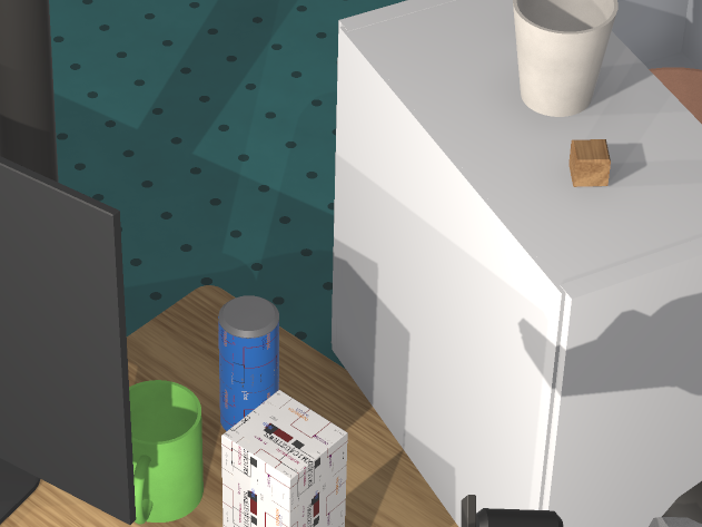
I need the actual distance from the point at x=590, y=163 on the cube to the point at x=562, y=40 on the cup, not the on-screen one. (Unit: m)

About 0.1 meters.

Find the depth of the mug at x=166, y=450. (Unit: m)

About 2.1 meters.

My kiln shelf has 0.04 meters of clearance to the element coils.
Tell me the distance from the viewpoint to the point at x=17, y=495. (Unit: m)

About 2.17 meters.

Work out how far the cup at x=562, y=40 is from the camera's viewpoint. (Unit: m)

About 1.93 meters.

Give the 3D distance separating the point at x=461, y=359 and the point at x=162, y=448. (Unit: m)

About 0.26 meters.

